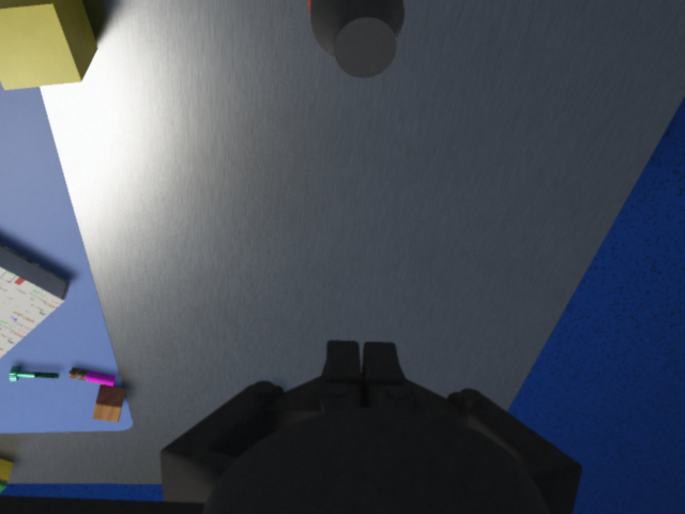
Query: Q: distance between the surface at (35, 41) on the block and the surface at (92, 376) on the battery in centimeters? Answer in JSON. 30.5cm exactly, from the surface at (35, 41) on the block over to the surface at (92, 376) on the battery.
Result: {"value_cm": 30.5}
